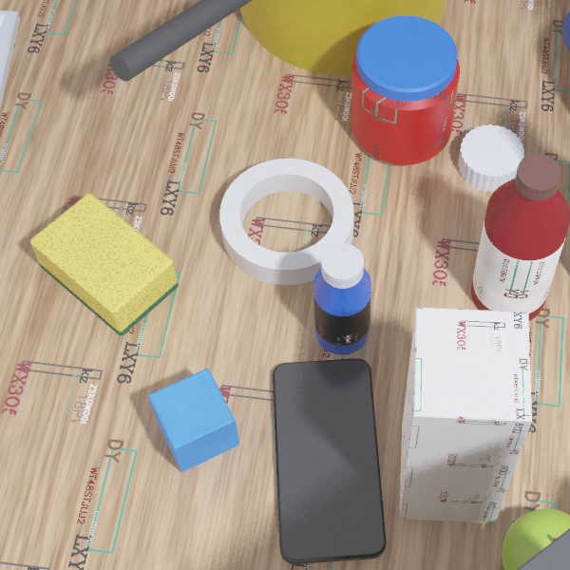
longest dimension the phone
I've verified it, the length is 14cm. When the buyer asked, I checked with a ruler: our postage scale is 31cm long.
14cm

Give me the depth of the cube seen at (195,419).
about 74.2cm

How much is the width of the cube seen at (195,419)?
about 4.4cm

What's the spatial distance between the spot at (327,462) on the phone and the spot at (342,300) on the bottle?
about 10.8cm

